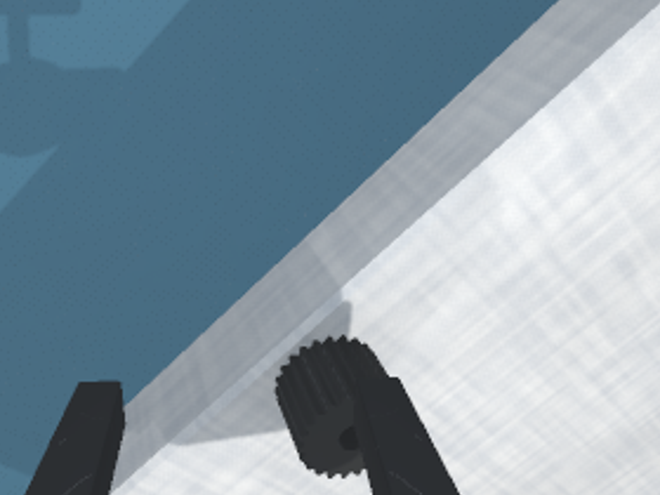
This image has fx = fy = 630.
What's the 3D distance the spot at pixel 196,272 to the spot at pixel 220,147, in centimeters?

19.5

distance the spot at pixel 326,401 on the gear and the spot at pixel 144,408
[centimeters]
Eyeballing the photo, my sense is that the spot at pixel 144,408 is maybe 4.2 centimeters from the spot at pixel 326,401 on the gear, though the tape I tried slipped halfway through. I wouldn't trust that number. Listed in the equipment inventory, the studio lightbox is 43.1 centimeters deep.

6.5

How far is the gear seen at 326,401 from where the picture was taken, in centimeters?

14.5

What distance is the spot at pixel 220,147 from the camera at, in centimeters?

81.4

